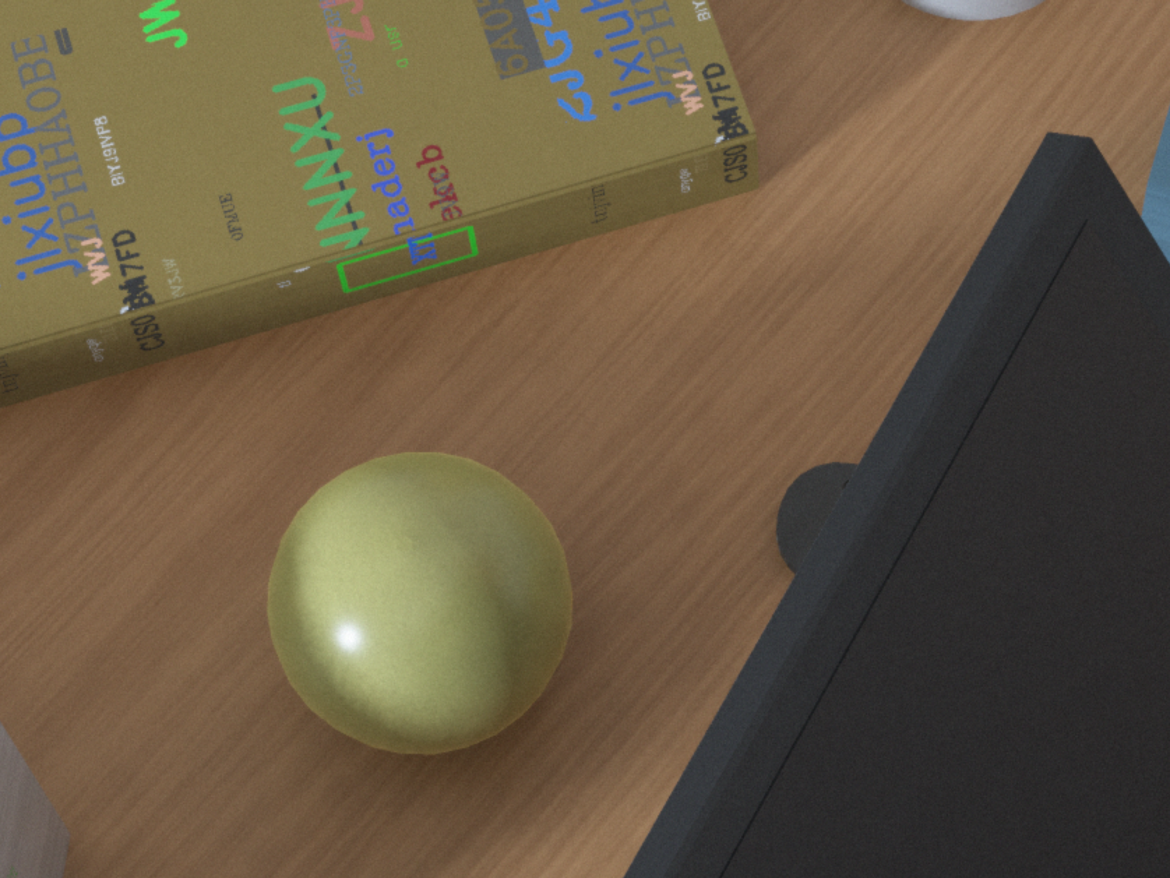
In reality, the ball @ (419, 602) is 55 mm wide.
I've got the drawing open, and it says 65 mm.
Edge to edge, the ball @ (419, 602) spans 65 mm.
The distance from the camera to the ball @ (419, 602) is 746 mm.
